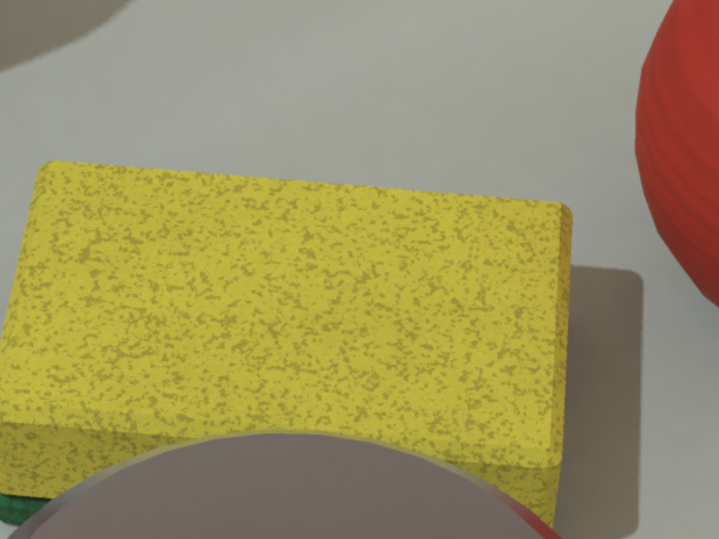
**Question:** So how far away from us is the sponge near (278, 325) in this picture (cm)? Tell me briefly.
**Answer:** 45.7 cm, roughly.

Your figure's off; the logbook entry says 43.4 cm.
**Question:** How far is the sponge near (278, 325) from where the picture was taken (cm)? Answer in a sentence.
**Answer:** The depth is 43.4 cm.

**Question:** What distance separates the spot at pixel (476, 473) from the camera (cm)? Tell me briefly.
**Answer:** Depth: 42.2 cm.

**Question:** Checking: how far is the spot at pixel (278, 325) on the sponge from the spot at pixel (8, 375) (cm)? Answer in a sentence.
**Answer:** It comes to 3.9 cm.

